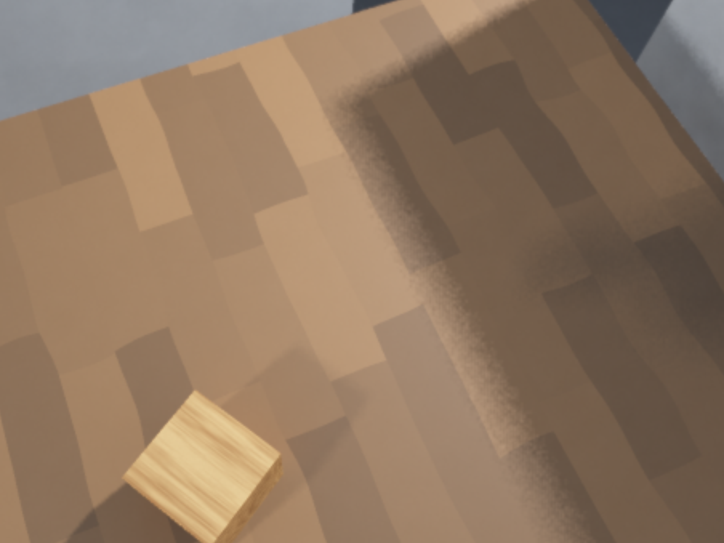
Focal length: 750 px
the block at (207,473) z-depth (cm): 23
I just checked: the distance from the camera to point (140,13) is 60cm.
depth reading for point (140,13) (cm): 60
